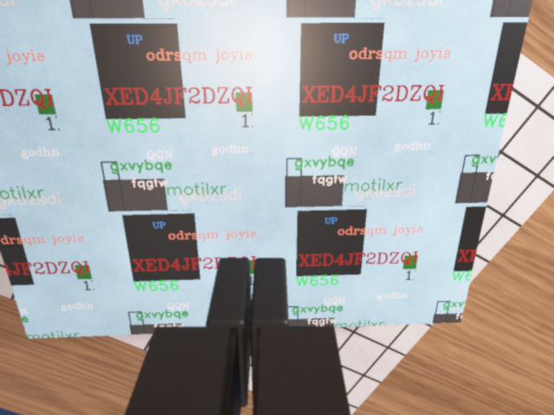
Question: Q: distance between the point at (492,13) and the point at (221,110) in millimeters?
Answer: 128

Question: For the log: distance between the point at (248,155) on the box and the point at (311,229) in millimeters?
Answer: 53

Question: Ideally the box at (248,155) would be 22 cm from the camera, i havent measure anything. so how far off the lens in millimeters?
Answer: 210

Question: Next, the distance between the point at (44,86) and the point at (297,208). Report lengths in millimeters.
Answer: 131

